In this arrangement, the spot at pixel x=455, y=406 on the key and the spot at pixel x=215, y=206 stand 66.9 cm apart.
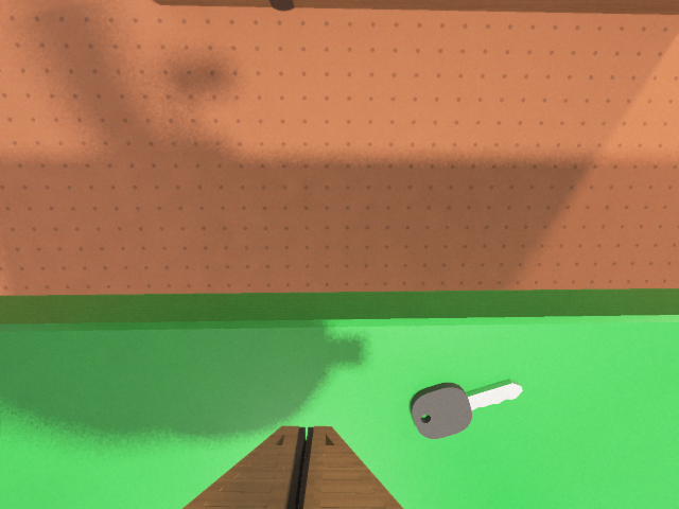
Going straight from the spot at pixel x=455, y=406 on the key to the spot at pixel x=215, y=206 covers 66.9 cm.
